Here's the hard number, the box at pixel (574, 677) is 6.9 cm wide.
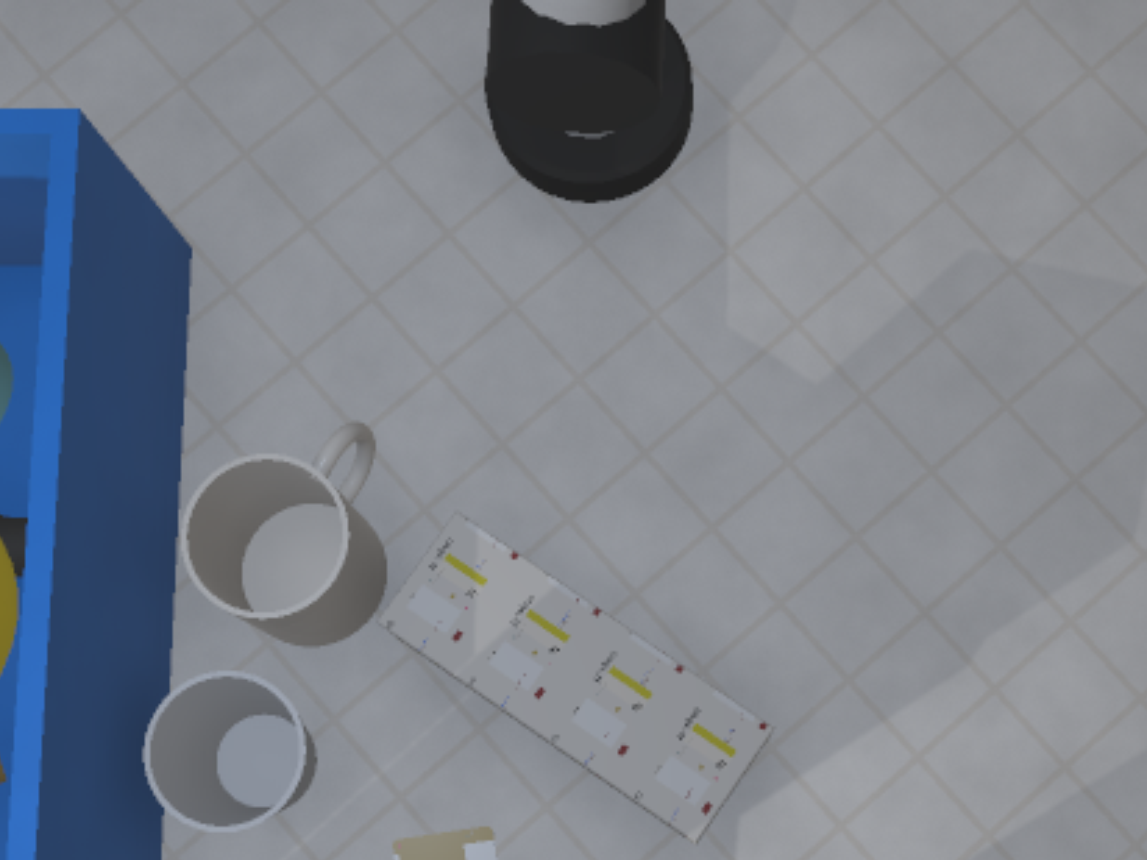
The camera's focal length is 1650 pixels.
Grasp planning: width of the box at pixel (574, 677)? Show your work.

Physical span = 6.9 cm (from the question)
Answer: 6.9 cm
